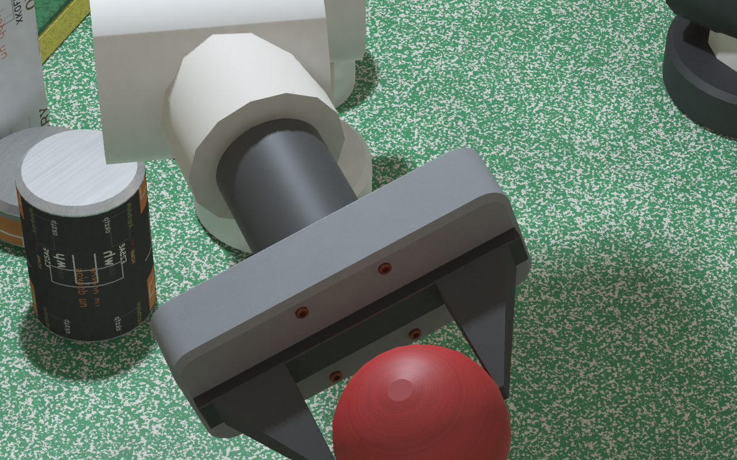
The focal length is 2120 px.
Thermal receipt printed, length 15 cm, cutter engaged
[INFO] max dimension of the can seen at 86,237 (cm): 12.6
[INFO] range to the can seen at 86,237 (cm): 119.8
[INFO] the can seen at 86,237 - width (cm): 7.3
